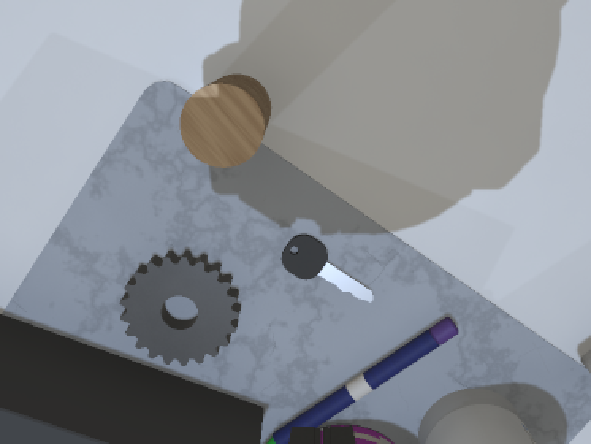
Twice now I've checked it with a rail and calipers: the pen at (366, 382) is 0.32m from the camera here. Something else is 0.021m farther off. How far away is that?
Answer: It works out to 0.341m.
